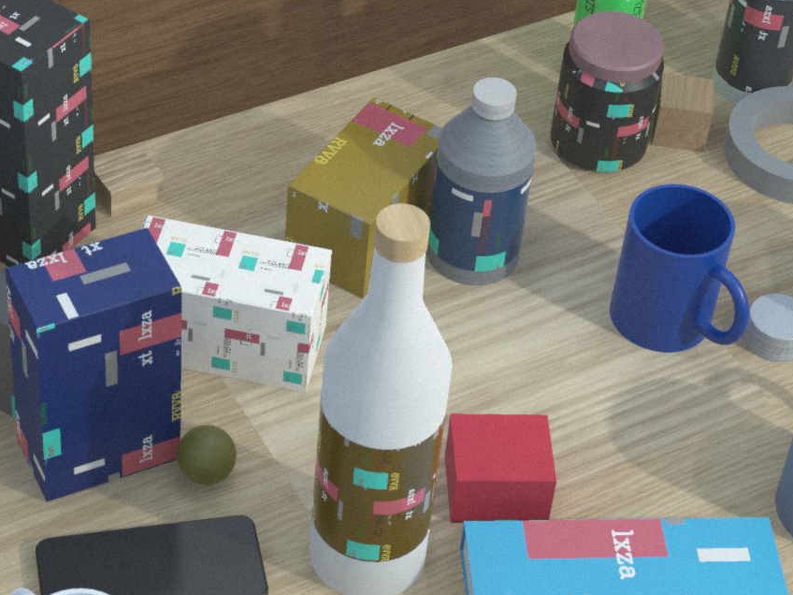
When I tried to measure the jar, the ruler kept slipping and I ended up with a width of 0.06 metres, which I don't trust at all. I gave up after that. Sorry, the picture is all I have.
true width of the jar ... 0.07 metres
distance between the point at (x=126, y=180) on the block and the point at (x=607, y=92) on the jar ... 0.36 metres
